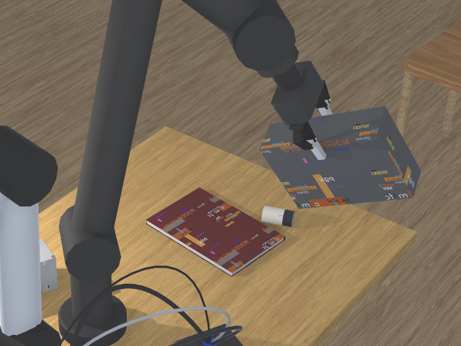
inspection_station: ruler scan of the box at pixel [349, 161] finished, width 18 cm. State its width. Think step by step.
Real size ≈ 18.0 cm, as given
Answer: 18.0 cm
